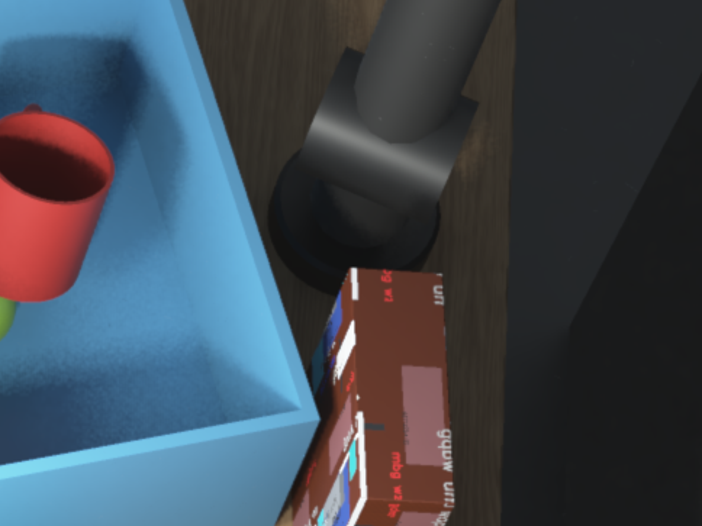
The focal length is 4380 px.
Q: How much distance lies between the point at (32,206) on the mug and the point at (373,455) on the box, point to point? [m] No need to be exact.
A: I'd say 0.3 m.
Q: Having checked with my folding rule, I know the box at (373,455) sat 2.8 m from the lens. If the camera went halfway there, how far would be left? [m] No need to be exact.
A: It works out to 1.4 m.
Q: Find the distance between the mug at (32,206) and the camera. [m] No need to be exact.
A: That's 2.9 m.
